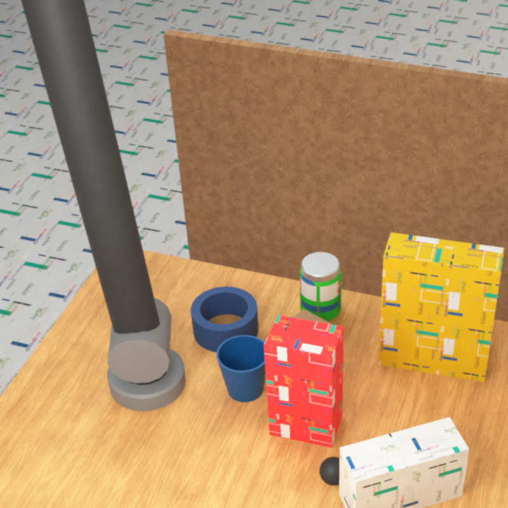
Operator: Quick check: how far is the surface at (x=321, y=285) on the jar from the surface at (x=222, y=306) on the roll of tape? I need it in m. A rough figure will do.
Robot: 0.2m.
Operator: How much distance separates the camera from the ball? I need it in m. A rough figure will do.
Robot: 1.4m.
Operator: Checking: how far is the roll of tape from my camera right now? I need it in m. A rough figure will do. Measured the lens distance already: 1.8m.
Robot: 1.8m.
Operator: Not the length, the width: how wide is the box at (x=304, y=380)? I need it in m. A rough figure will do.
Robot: 0.1m.
